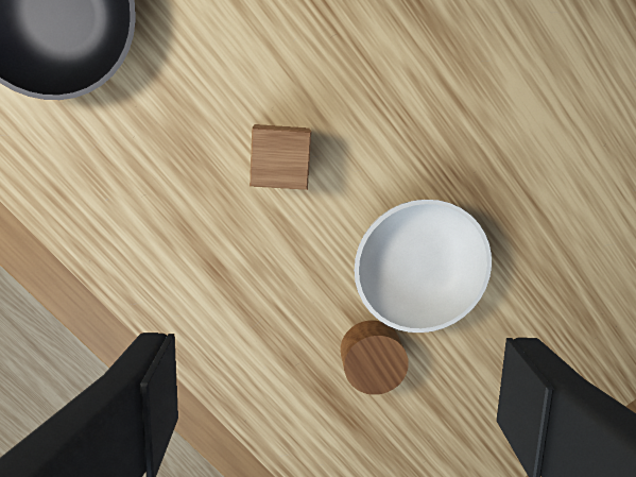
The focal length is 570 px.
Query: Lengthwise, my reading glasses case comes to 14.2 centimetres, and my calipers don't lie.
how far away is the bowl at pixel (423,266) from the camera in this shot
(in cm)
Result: 40.4 centimetres
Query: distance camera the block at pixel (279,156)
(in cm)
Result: 34.7 centimetres
